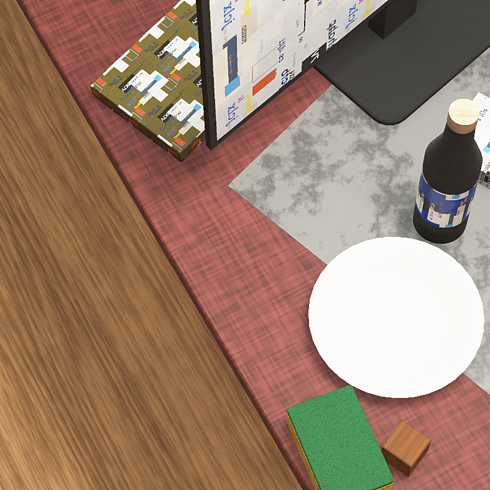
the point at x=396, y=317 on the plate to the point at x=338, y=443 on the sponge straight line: 0.17 meters
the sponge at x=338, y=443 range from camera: 1.54 meters
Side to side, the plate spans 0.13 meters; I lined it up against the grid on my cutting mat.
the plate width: 0.13 meters
